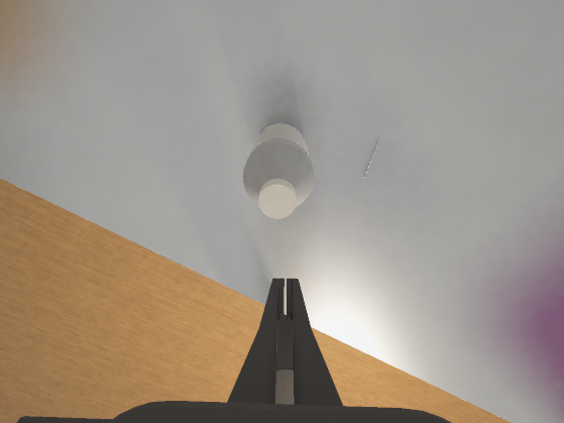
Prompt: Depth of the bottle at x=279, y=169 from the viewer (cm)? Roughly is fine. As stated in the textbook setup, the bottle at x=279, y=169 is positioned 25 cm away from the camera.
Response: 25 cm.

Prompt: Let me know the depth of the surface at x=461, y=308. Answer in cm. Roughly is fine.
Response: 52 cm.

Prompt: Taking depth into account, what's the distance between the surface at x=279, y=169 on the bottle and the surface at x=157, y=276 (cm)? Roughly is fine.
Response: 162 cm.

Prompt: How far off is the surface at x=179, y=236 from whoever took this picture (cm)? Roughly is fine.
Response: 46 cm.

